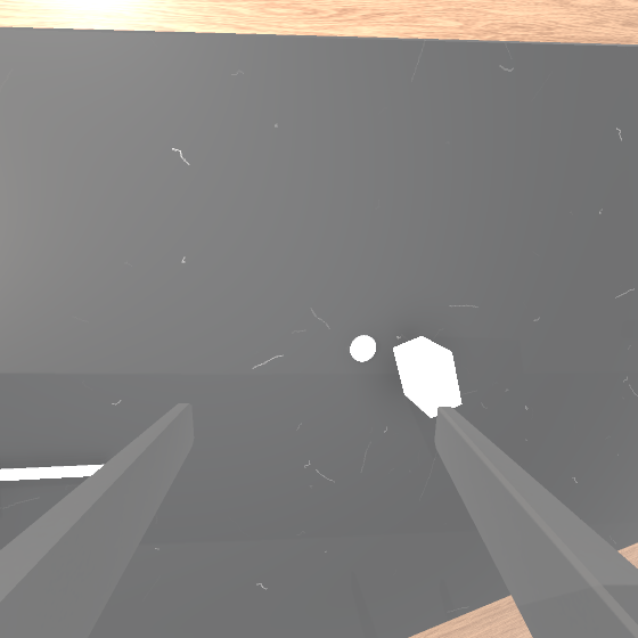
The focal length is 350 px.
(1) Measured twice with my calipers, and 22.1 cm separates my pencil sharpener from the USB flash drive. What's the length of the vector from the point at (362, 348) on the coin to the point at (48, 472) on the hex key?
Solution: 21 cm
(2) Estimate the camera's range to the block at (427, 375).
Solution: 22.7 cm
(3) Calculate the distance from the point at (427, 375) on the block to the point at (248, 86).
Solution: 20.2 cm
